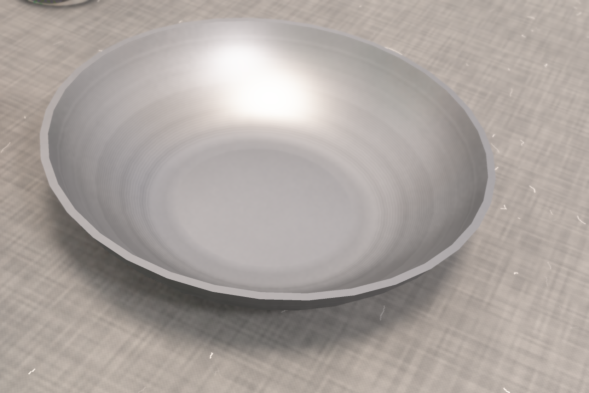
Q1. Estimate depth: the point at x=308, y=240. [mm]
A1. 357 millimetres

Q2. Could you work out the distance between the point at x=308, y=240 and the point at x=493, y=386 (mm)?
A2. 93 millimetres

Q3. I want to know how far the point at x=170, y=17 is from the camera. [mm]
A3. 487 millimetres

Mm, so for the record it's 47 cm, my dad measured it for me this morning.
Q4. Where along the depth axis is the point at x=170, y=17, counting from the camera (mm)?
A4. 470 millimetres

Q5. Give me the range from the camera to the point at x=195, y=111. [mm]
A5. 389 millimetres

